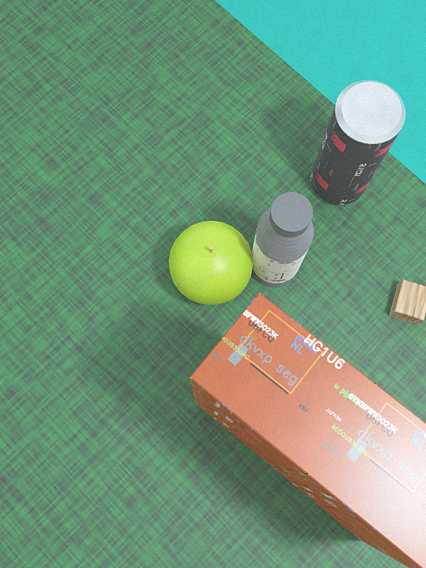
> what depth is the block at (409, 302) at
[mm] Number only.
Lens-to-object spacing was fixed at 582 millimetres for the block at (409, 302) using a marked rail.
582
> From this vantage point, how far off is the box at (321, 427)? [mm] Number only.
375
